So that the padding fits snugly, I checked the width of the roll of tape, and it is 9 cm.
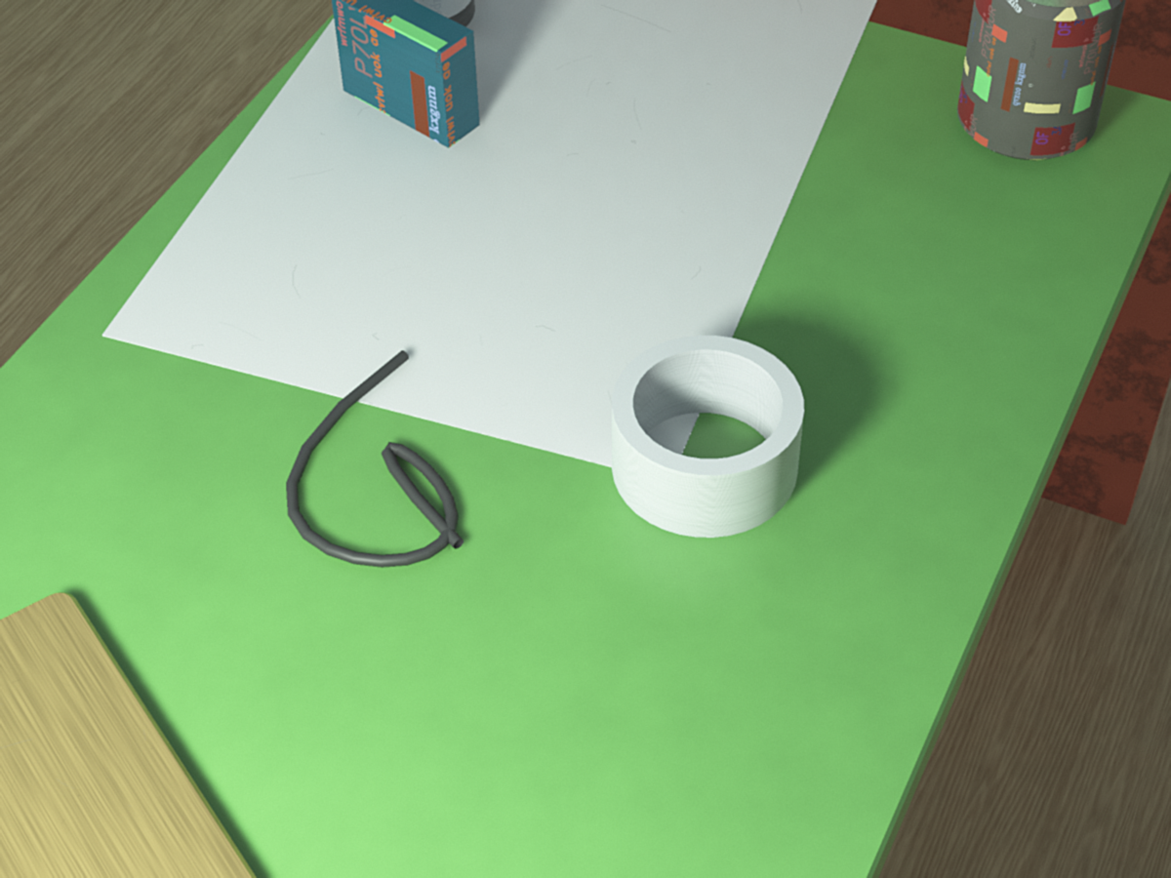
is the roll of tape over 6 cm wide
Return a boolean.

True

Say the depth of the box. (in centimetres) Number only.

113

